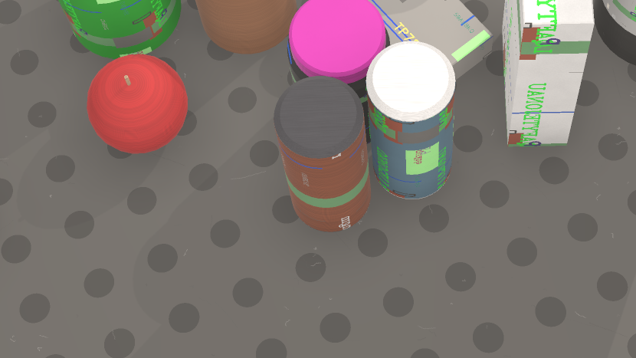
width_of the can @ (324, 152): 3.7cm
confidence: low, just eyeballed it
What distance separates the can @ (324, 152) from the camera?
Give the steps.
Actual size ≈ 5.1 cm
Endpoints: (282, 159), (366, 148)
Apparent size = √((366 - 282)² + (159 - 148)²) = 85 px
Focal length ≈ 1420 px
Distance = focal length · actual size / apparent size = 1420 · 5.1 / 85 = 85.2 cm
